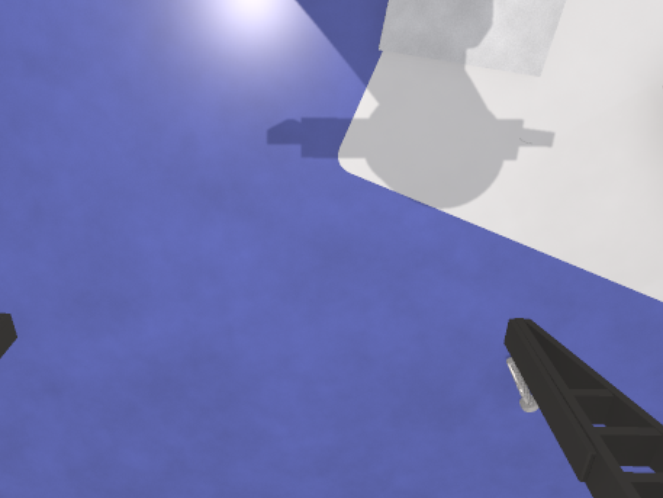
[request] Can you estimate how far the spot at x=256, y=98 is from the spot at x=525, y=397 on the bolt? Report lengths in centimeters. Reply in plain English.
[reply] Between the spot at x=525, y=397 on the bolt and the spot at x=256, y=98, the distance is 33.3 cm.
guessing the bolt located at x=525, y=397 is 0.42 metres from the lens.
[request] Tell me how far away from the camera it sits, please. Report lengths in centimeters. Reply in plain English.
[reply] The distance between the lens and the bolt located at x=525, y=397 is 46.1 cm.
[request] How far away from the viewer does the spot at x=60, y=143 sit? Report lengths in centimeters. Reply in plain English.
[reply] The camera depth at the spot at x=60, y=143 is 37.7 cm.
